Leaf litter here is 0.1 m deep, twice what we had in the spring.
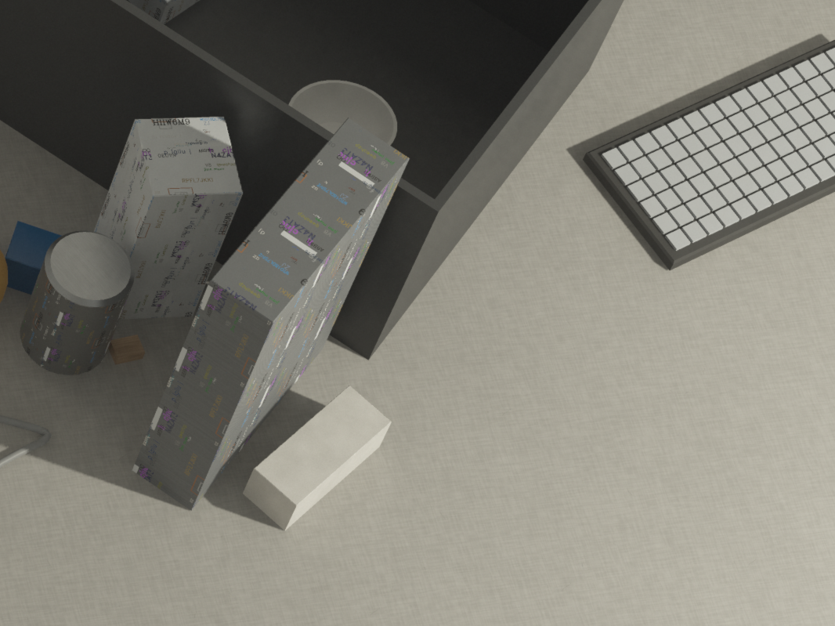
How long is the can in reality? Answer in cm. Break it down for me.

Distance ≈ 370.9 cm
Endpoints: (52, 371), (101, 234)
Apparent span = sqrt((101 - 52)^2 + (371 - 234)^2) = 145 px
Focal length ≈ 4570 px
Actual span = distance * apparent span / focal length = 370.9 * 145 / 4570 = 11.8 cm
